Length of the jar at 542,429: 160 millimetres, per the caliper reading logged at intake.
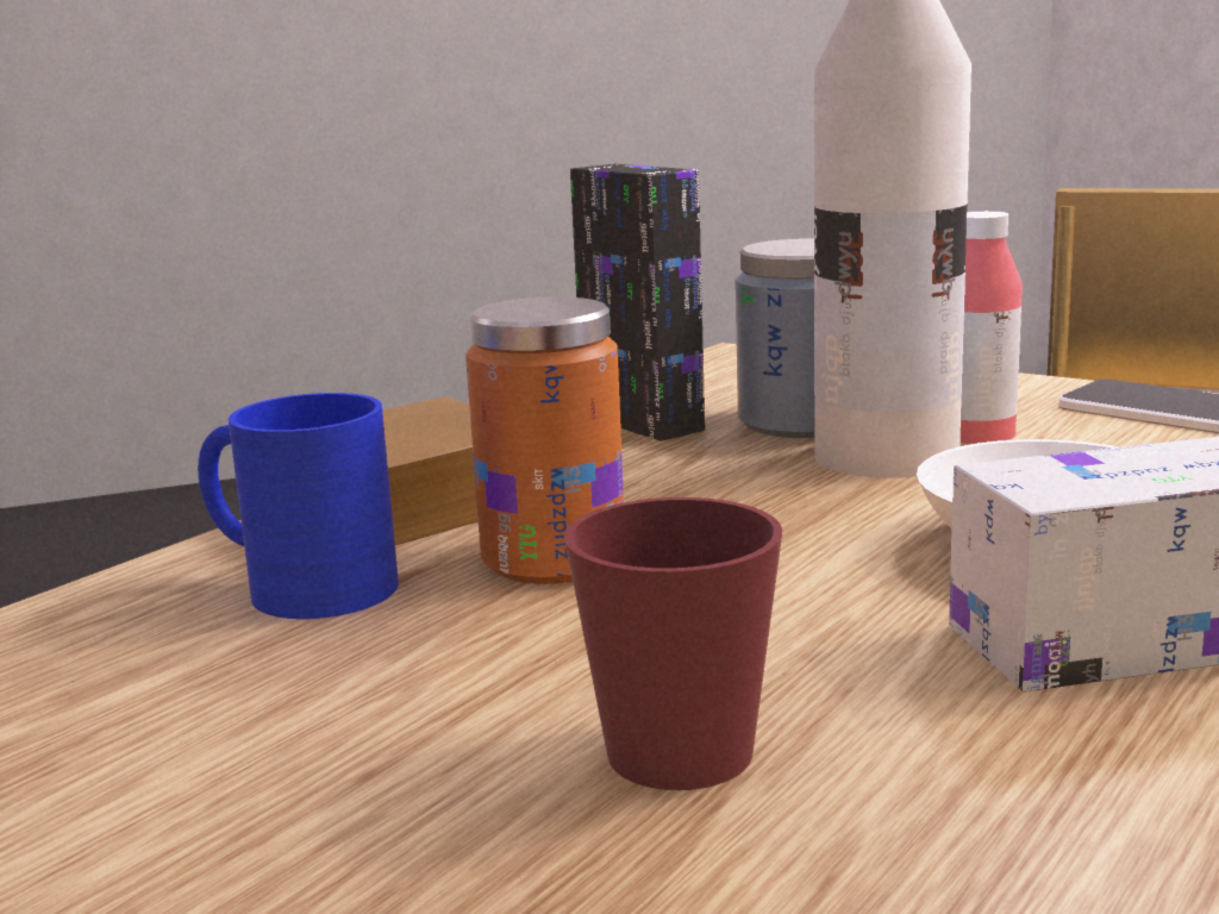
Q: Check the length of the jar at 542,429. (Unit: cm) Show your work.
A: True size ≈ 16.0 cm (as stated)
Answer: 16.0 cm
